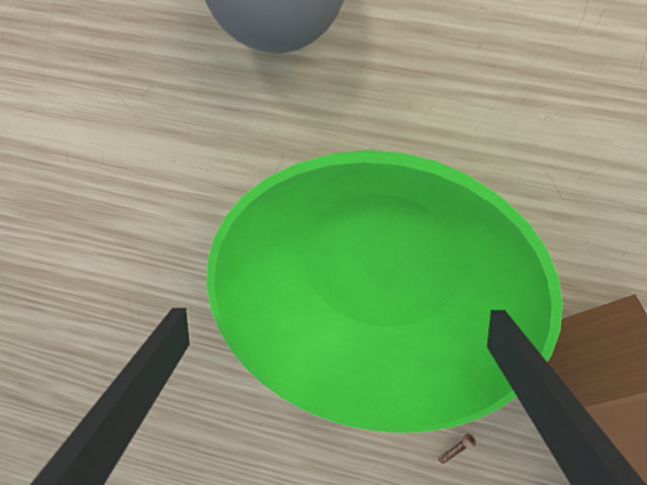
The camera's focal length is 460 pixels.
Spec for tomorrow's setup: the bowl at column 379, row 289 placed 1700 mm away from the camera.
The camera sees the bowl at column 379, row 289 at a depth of 186 mm.
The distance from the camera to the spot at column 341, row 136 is 161 mm.
